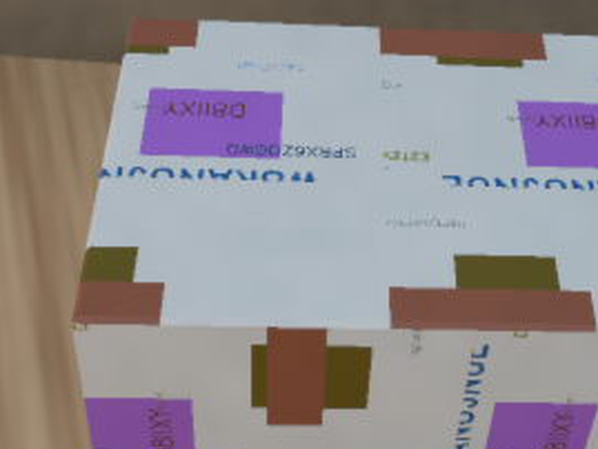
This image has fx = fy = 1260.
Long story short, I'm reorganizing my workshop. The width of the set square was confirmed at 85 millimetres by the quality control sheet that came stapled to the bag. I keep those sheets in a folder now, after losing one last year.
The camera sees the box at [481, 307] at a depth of 177 millimetres.
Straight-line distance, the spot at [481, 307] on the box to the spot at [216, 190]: 44 millimetres.
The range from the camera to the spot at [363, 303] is 177 millimetres.
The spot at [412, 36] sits 218 millimetres from the camera.
